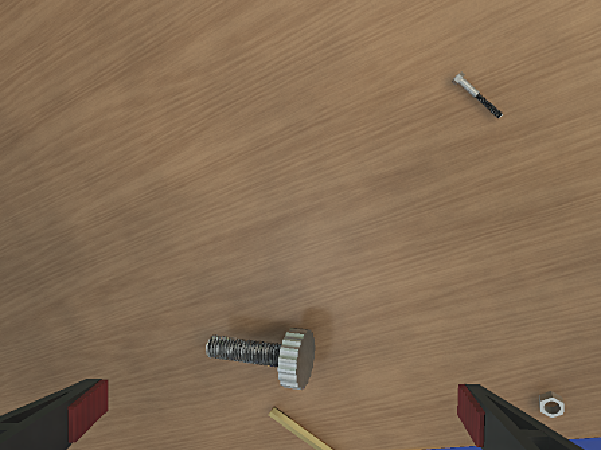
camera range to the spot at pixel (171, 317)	27 centimetres
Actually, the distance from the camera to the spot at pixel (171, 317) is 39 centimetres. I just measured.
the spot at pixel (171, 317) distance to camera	39 centimetres
